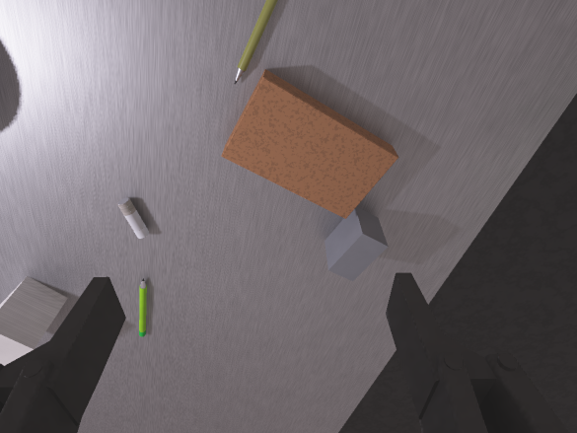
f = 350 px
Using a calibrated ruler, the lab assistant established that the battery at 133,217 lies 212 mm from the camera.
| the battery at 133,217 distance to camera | 212 mm. |
